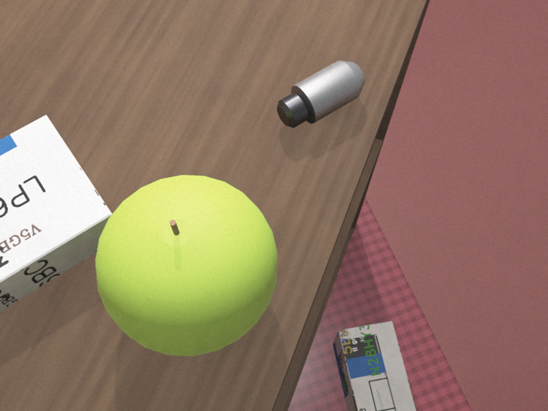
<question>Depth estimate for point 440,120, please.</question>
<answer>The depth is 1.703 m.</answer>
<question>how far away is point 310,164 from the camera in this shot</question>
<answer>0.333 m from the camera.</answer>
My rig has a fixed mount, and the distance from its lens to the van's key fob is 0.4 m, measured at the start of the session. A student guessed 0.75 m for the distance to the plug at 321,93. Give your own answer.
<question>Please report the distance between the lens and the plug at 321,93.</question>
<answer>Roughly 0.325 m from the viewpoint.</answer>
